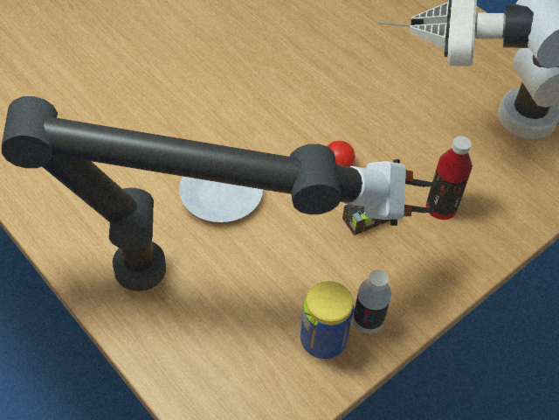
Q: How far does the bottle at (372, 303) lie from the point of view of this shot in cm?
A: 126.9
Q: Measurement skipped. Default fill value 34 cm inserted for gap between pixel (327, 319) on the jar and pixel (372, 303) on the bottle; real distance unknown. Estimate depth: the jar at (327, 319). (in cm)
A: 121.4
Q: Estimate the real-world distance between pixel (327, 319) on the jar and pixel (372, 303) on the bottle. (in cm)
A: 9.4
